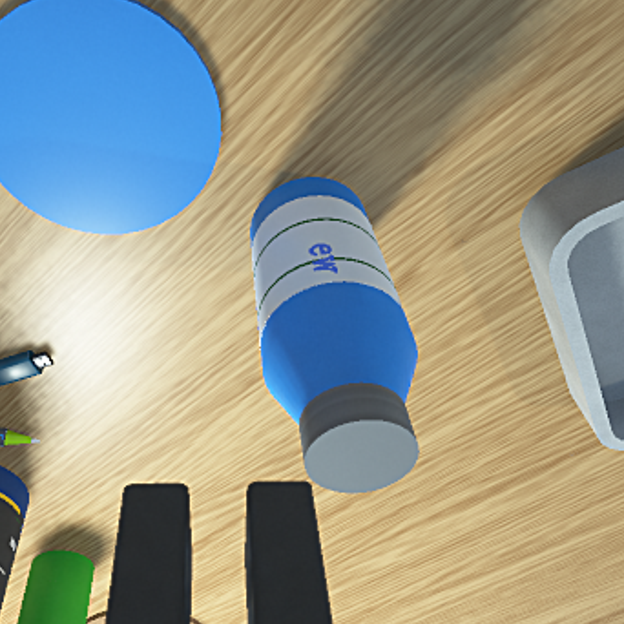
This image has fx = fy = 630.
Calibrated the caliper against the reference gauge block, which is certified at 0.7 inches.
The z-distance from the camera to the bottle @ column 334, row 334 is 6.9 inches.
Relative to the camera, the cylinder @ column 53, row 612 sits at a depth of 13.7 inches.
